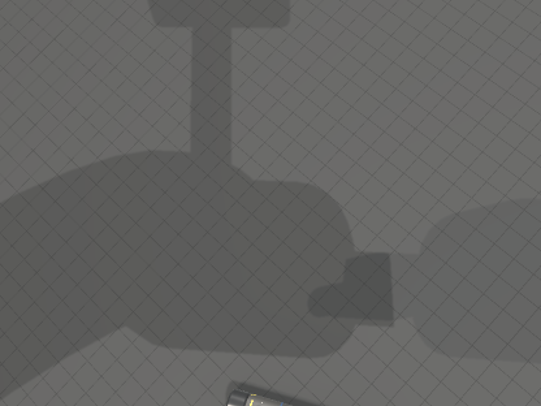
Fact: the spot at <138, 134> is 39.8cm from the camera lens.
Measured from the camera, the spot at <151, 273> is 36.9cm away.
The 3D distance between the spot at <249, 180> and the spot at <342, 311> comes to 9.9cm.
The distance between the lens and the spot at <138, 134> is 39.8cm.
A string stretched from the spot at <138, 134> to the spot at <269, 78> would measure 9.3cm.
